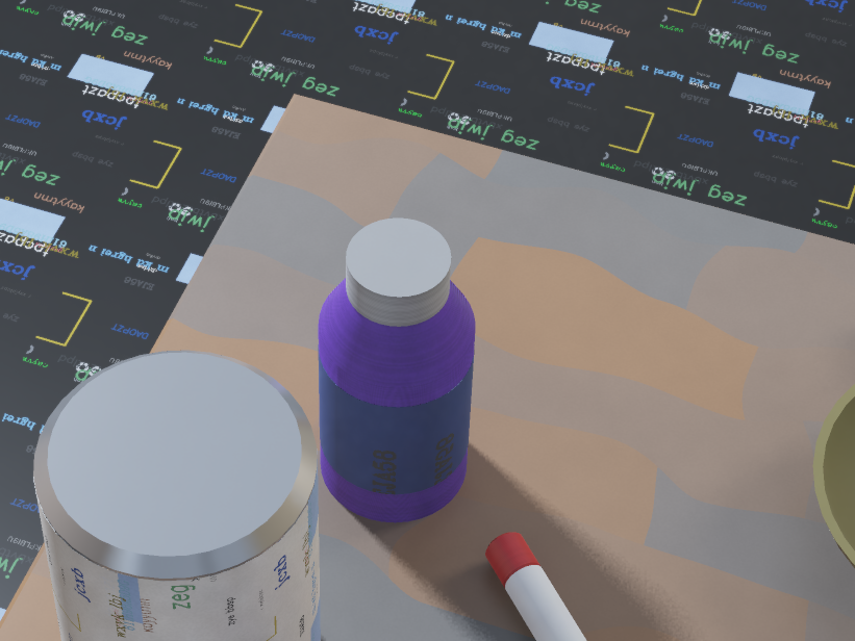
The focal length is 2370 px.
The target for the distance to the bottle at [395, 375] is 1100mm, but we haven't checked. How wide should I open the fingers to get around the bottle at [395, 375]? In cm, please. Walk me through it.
Depth ~ 69.8 cm
Edges: (319, 369), (472, 369)
Span in pixels = 472 - 319 = 153 px
Actual span = depth * span in pixels / focal length = 69.8 * 153 / 2370 = 4.5 cm
